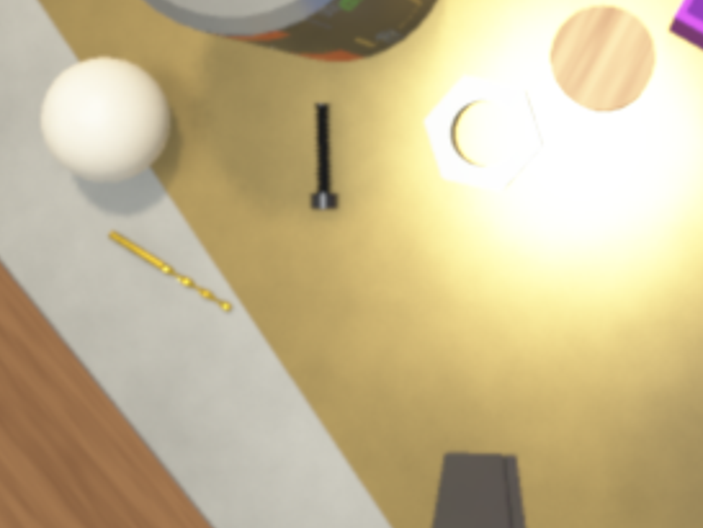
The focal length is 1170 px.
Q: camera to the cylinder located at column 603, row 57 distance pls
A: ~32.5 cm.
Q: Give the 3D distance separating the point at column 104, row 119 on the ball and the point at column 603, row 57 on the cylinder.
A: ~15.2 cm.
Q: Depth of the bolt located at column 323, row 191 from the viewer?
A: ~38 cm.
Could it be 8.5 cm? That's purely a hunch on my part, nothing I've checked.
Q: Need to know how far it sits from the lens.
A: ~38 cm.
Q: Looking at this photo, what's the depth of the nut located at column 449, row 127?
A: ~35.8 cm.
